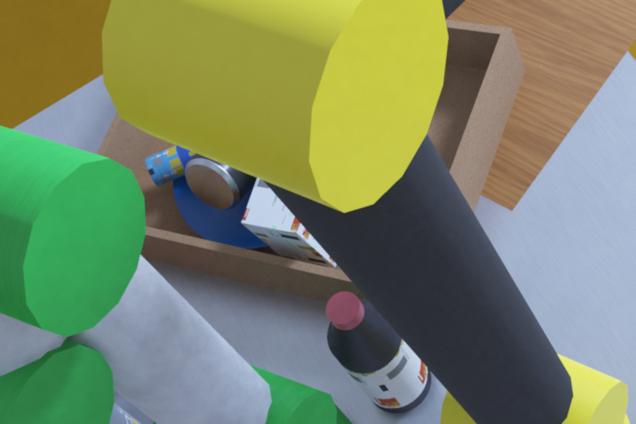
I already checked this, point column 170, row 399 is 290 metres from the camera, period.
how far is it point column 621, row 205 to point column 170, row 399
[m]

about 0.517 metres

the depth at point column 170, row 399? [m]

Roughly 0.951 metres. The 290 metres figure must have the wrong number or unit.

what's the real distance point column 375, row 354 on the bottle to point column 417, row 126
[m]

about 0.548 metres

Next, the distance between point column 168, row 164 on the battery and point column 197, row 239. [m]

about 0.122 metres

